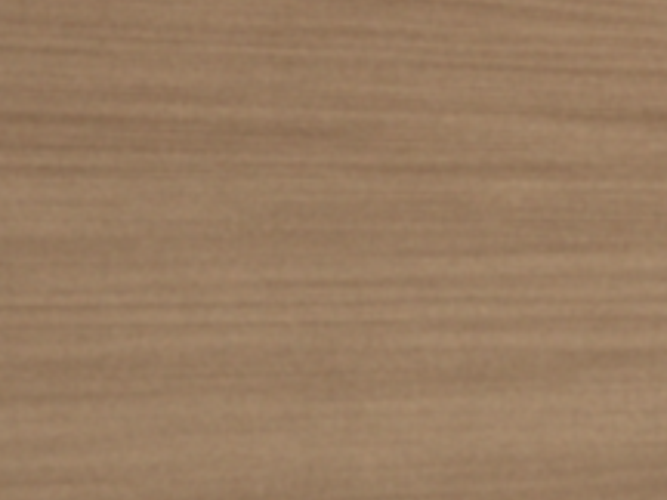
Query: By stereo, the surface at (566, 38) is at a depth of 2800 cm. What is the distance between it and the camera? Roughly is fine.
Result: That 2800 cm doesn't fit this picture. I'd estimate 40 cm.
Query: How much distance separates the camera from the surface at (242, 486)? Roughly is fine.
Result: The surface at (242, 486) sits about 25 cm away.
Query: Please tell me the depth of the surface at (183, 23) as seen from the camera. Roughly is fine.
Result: 38 cm or so.
